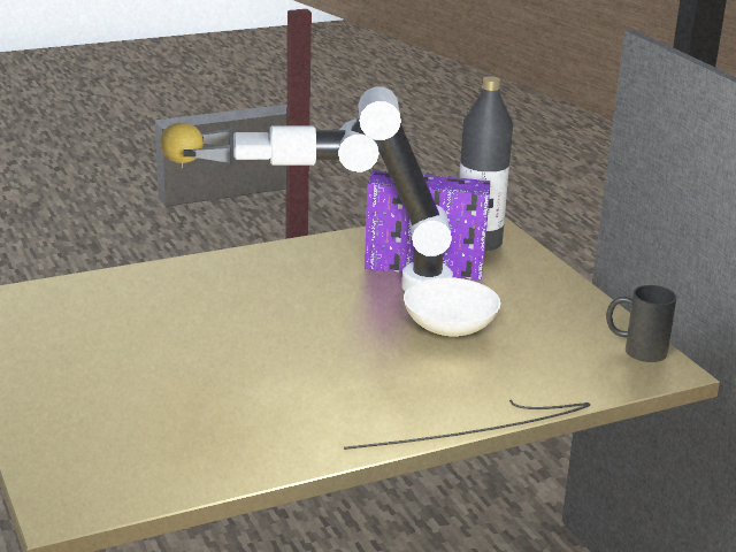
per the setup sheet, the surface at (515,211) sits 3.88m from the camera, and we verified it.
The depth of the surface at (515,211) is 3.88m.
